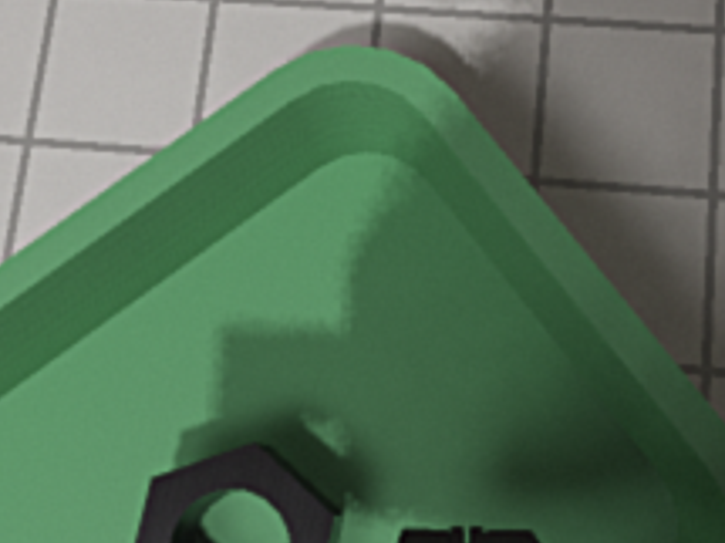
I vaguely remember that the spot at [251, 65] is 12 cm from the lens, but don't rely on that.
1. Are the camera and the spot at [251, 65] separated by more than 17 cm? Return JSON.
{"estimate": true}
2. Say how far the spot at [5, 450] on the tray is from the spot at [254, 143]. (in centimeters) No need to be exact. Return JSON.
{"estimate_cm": 8}
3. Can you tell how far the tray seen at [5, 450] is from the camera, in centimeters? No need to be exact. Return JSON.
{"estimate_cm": 18}
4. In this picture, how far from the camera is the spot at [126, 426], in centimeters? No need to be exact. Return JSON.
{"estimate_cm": 18}
